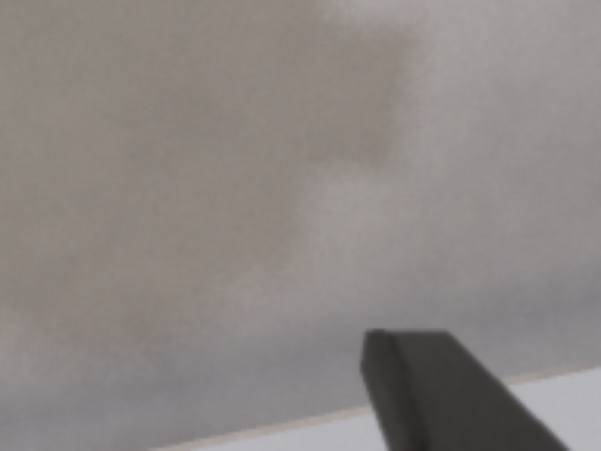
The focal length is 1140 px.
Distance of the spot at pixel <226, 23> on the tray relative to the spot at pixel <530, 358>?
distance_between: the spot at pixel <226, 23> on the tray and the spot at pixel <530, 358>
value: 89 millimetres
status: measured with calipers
89 millimetres

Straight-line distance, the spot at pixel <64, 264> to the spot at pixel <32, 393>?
34 millimetres

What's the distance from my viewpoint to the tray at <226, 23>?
194 millimetres

